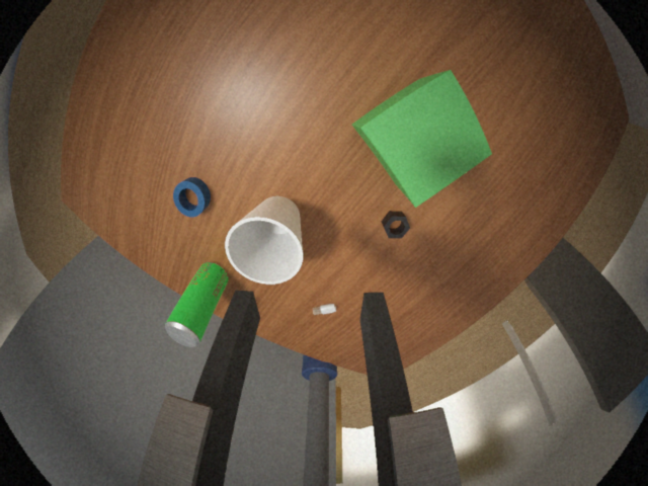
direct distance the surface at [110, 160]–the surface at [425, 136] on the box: 443mm
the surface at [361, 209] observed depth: 286mm
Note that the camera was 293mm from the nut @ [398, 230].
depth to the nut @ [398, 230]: 293mm
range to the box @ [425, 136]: 166mm
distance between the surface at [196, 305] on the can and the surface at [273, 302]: 146mm
